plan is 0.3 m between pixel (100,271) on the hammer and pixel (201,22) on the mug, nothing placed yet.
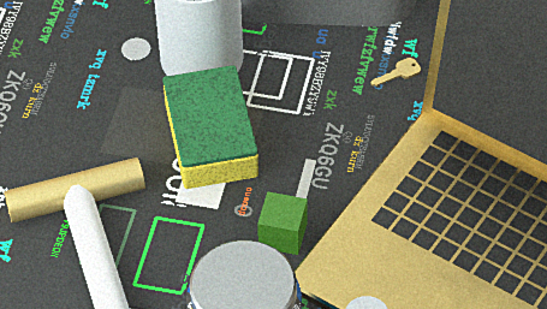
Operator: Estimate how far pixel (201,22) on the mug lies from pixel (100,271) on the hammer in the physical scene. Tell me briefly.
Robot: Approximately 0.23 m.
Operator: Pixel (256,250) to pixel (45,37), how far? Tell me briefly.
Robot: Close to 0.37 m.
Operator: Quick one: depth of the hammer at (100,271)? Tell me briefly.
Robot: Roughly 1.41 m from the viewpoint.
